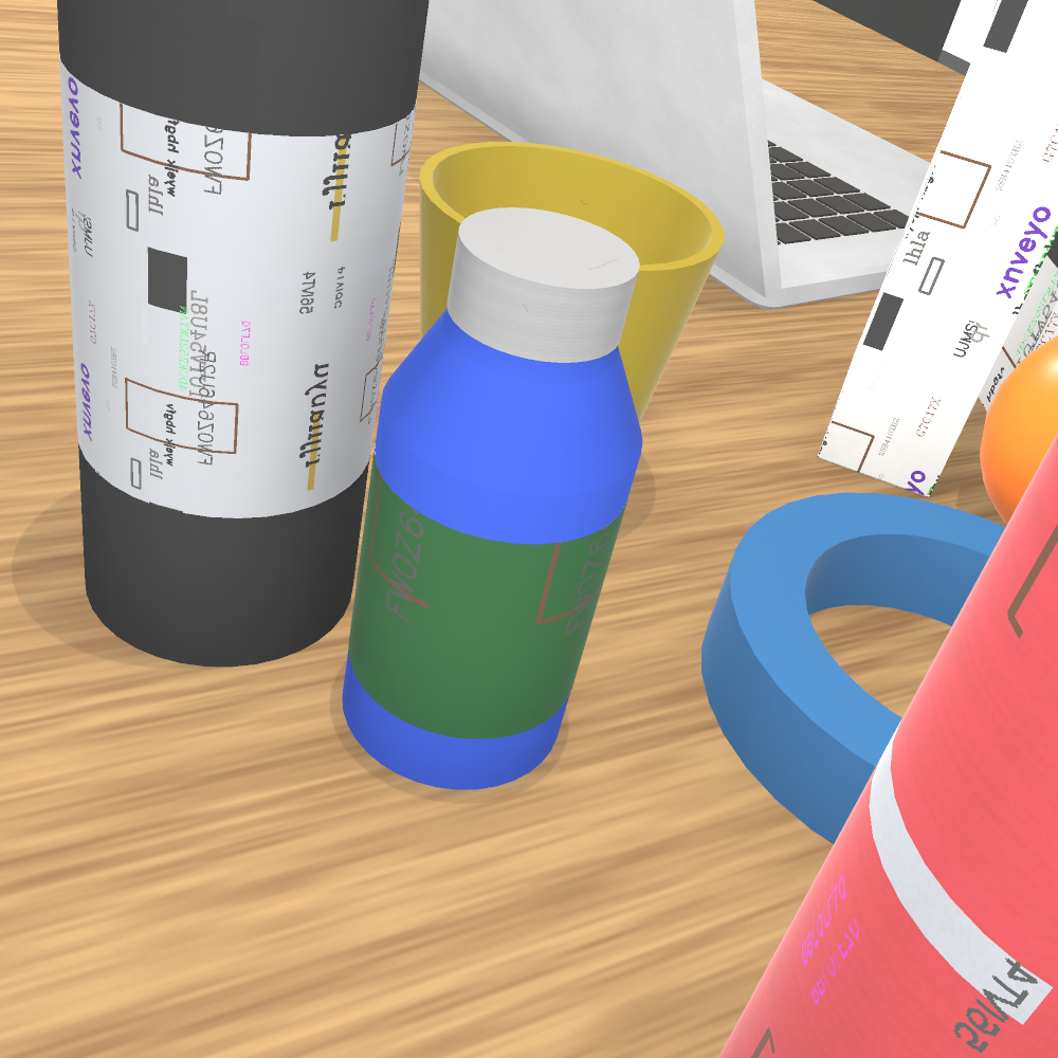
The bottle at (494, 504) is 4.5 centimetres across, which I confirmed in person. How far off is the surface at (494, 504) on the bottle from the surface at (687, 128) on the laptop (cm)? Straight line: 26.6 cm.
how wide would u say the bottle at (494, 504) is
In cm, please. 4.5 cm
